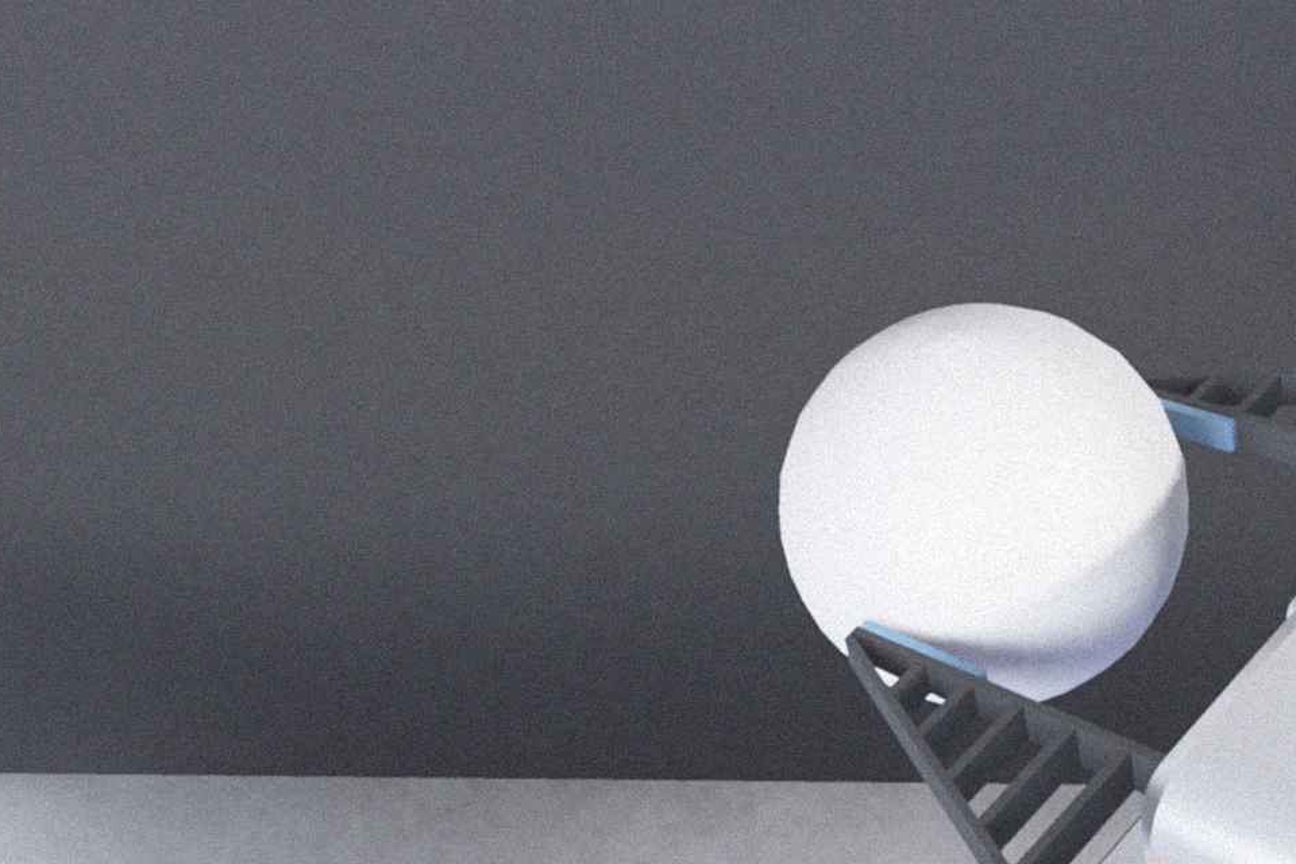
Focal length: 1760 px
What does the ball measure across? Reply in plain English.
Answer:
Just about 6.3 cm.
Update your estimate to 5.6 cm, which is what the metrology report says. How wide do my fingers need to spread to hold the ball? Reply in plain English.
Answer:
5.6 cm
